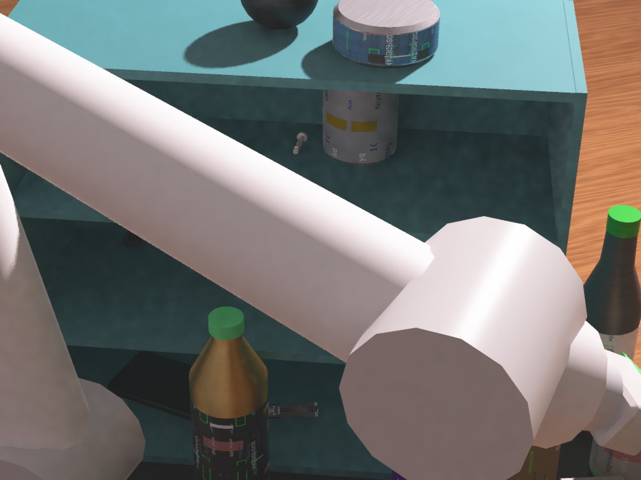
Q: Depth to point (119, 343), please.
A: 46 inches
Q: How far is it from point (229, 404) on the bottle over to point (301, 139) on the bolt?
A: 9.9 inches
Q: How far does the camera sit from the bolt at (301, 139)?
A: 46.9 inches
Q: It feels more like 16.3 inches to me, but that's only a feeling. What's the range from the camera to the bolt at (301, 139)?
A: 46.9 inches
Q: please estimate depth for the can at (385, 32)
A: 39.5 inches
